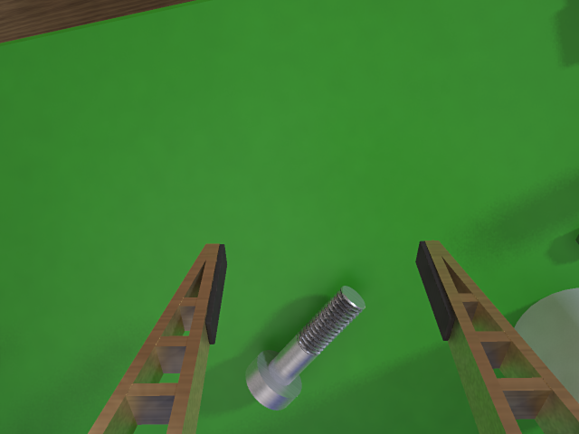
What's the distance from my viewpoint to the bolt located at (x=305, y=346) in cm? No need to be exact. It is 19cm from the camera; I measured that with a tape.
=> 19
